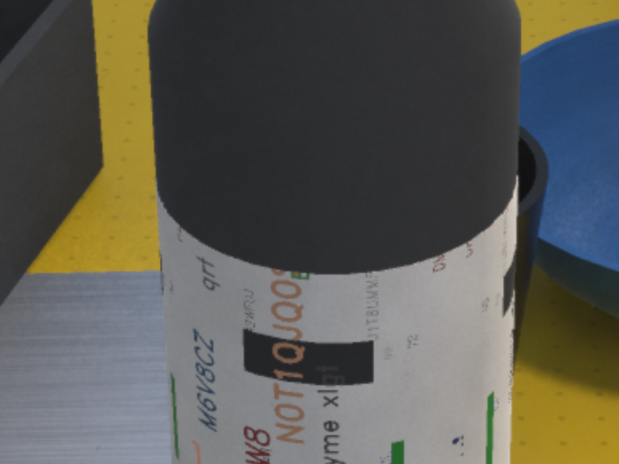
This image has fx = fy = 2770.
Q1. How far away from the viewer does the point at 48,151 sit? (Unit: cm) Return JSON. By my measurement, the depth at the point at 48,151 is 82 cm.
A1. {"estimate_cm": 82}

